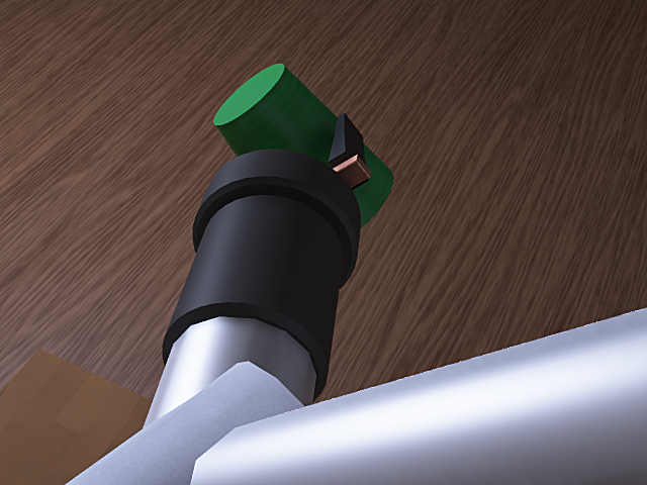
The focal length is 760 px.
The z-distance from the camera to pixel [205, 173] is 236.1 cm.
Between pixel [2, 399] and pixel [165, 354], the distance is 51.7 cm.
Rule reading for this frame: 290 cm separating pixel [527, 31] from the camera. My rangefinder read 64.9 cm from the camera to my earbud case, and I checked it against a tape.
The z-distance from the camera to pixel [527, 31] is 290 cm.
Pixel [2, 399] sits 75.4 cm from the camera.
